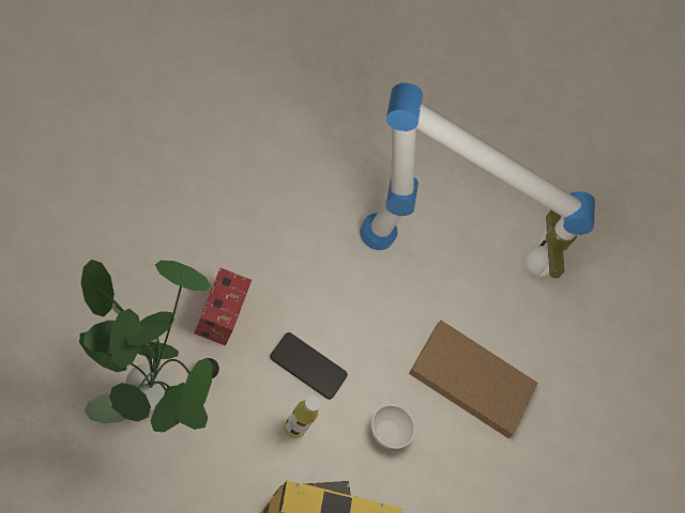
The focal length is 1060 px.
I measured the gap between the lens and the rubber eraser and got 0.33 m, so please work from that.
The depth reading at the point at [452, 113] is 2.61 m.
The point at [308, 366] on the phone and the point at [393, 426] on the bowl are 0.21 m apart.
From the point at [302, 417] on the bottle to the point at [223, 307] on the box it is 0.27 m.
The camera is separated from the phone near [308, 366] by 2.16 m.
